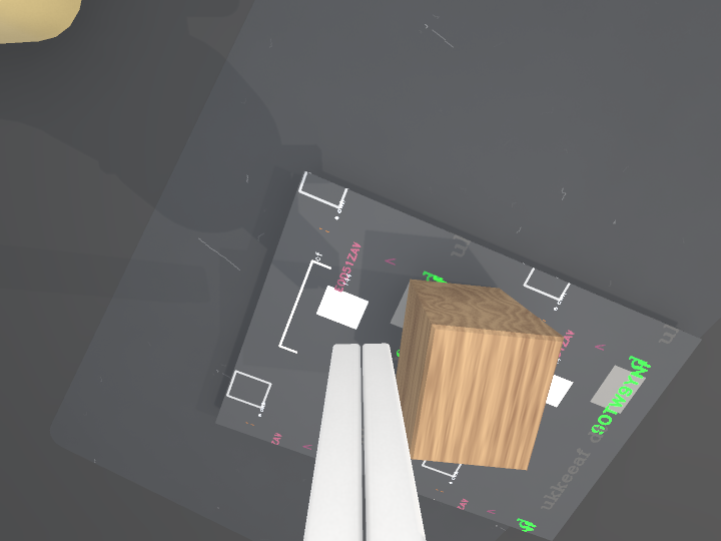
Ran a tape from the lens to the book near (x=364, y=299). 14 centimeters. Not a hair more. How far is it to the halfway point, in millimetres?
70 millimeters.
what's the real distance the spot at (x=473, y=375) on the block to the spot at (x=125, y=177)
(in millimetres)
Roughly 157 millimeters.
